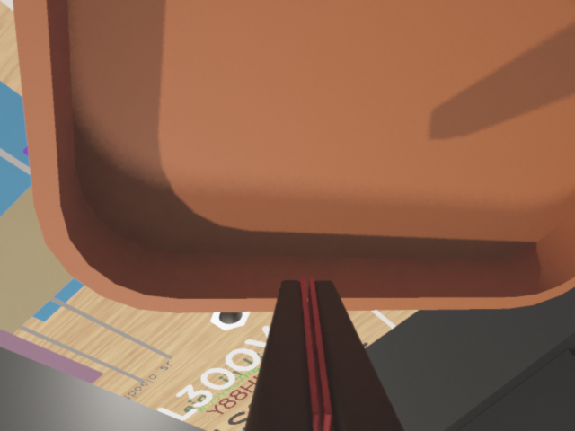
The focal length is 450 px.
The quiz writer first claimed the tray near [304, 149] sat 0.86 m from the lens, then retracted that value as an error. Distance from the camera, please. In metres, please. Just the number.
0.172

